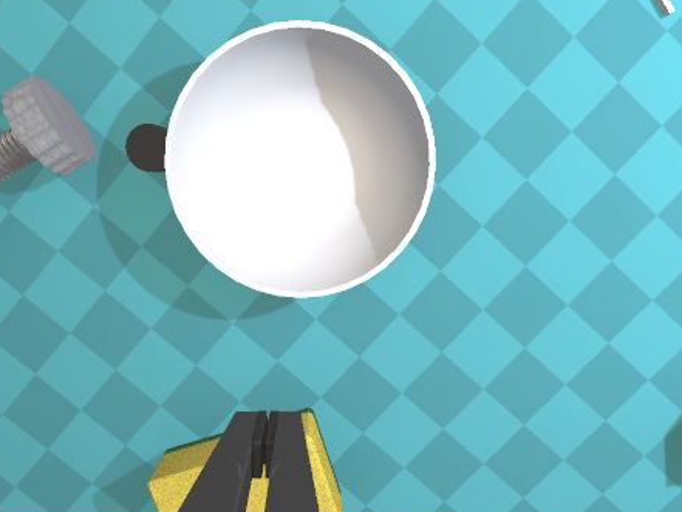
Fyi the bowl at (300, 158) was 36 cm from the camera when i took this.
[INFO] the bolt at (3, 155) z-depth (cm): 32
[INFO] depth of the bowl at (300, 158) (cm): 36
